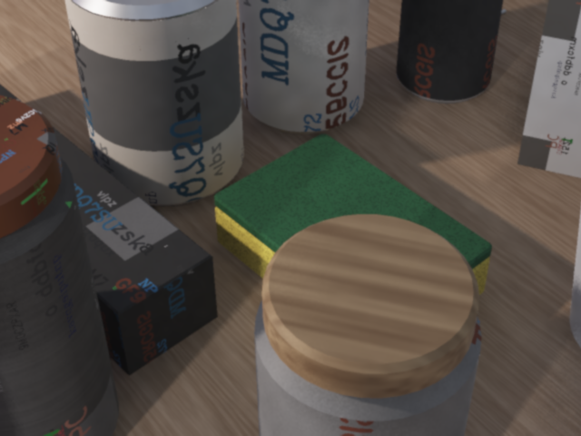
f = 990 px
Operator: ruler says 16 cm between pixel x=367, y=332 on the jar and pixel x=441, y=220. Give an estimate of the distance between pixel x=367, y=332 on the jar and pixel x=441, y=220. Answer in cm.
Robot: Measured point to point, pixel x=367, y=332 on the jar and pixel x=441, y=220 are 16 centimetres apart.
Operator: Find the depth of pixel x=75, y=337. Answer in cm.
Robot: Seen from the camera, pixel x=75, y=337 lies at a depth of 33.6 centimetres.
